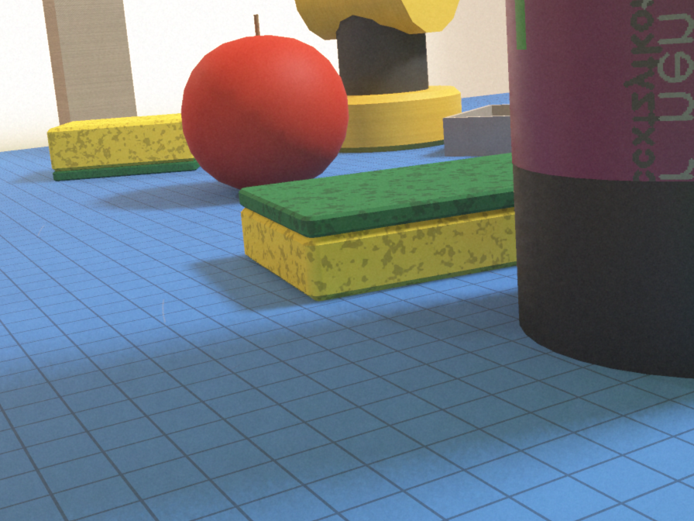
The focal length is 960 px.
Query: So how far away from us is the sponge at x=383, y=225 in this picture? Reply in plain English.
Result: About 27.2 cm.
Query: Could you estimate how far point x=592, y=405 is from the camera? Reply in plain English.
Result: 18.2 cm.
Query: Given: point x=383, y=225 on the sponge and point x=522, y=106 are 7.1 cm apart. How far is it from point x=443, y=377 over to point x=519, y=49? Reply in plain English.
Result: I get 7.3 cm.
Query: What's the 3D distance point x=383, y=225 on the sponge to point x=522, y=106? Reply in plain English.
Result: 7.1 cm
